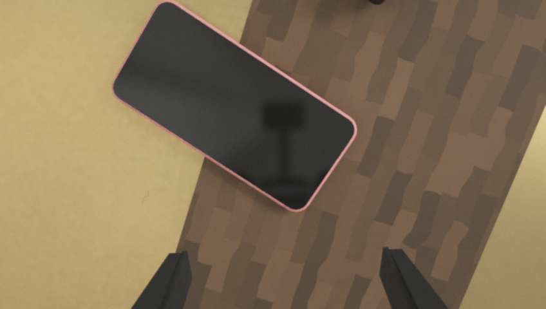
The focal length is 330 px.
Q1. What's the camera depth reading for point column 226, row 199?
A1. About 234 mm.

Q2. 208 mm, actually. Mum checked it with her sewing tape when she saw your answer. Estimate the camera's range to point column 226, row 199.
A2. 208 mm.

